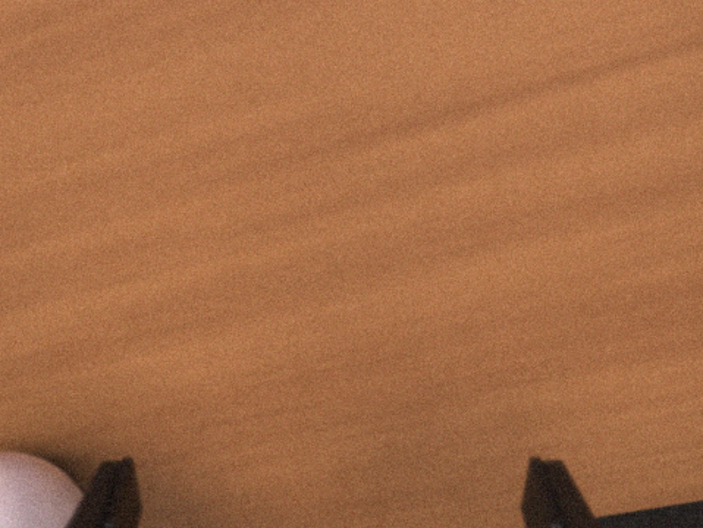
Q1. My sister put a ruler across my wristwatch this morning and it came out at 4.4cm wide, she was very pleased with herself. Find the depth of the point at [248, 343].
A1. About 15.6cm

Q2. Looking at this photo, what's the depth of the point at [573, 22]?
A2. About 12.5cm

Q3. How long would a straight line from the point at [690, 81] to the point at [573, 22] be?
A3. About 2.2cm

